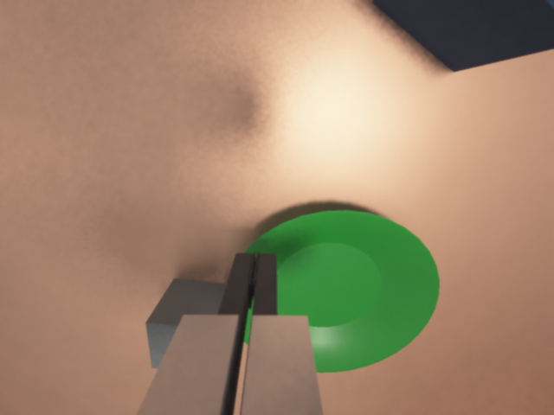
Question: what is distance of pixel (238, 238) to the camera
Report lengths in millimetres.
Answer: 179

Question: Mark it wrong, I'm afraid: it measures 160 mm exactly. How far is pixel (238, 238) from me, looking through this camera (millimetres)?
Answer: 160

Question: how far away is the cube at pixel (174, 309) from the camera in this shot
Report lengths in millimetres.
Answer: 148

